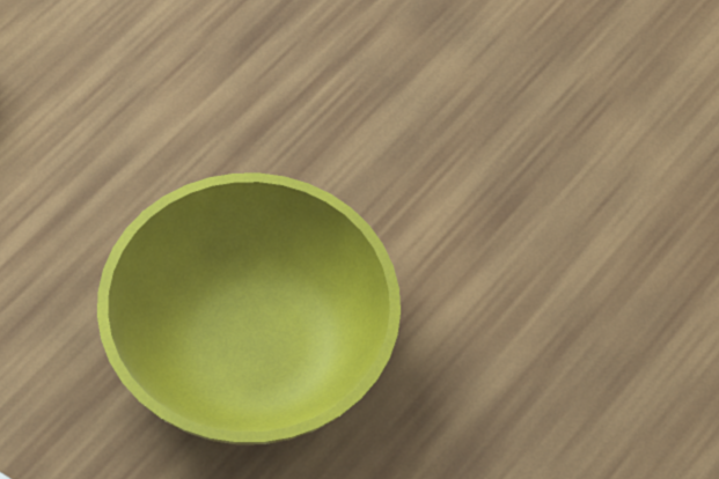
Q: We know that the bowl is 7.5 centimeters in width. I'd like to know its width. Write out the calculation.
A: Real size ≈ 7.5 cm (given)
There's nothing to calculate: the width is 7.5 cm.
